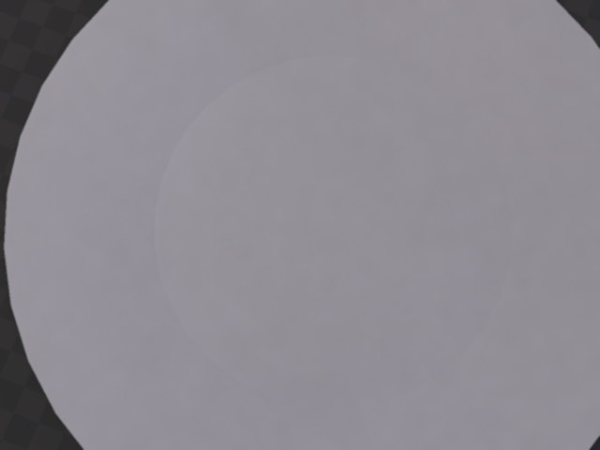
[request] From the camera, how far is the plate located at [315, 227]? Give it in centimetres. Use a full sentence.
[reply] The distance from the camera to the plate located at [315, 227] is 27.9 cm.
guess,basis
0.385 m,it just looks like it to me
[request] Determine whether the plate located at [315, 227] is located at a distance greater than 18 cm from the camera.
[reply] yes
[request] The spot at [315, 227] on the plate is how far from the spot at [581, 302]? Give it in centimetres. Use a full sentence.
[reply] In the real scene, the spot at [315, 227] on the plate and the spot at [581, 302] are separated by 9.2 cm, point to point.
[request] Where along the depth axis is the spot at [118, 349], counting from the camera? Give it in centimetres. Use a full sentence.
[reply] The spot at [118, 349] is at a depth of 26.4 cm.
